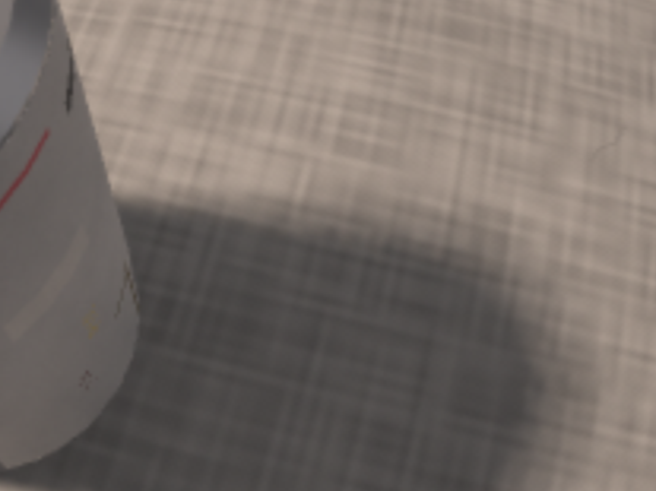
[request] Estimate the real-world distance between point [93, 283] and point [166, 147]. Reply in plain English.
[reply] Going straight from point [93, 283] to point [166, 147] covers 8 cm.
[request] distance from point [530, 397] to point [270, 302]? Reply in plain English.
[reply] The distance from point [530, 397] to point [270, 302] is 6.4 cm.
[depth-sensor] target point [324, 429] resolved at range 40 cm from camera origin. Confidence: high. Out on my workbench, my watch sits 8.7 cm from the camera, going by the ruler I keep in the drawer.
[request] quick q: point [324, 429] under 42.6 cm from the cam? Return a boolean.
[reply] True
